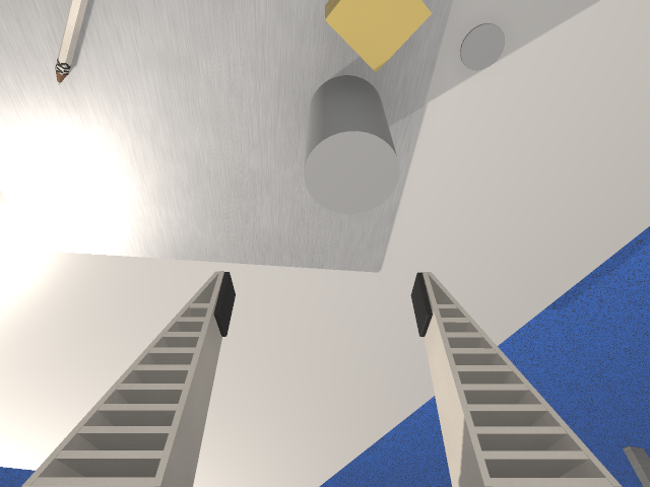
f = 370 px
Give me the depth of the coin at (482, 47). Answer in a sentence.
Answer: Its depth is about 21.6 centimeters.
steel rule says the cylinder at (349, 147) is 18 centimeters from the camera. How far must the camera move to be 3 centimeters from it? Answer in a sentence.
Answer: It works out to 15 centimeters.
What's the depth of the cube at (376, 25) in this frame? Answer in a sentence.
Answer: That's 18.2 centimeters.
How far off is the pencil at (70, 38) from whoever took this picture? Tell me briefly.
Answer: 21.3 centimeters.
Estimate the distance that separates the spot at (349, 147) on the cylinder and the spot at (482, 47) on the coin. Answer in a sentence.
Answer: I get 11.6 centimeters.
